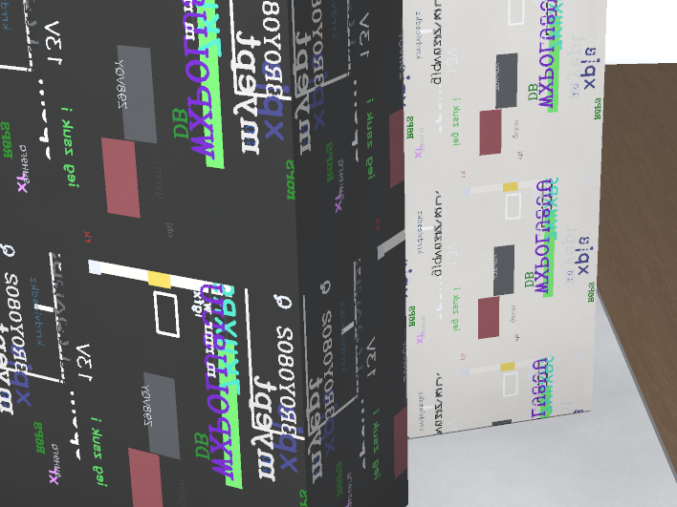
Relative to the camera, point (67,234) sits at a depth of 379 mm.
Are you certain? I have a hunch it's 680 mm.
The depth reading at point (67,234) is 379 mm.
